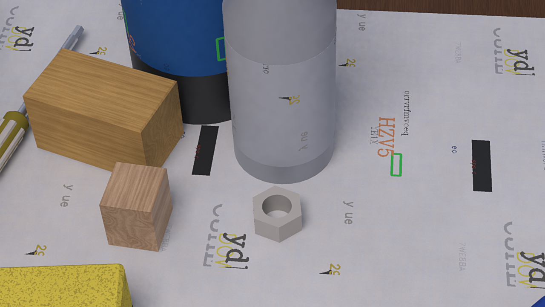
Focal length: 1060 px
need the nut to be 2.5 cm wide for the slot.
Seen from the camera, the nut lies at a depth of 58.7 cm.
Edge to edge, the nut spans 2.6 cm.
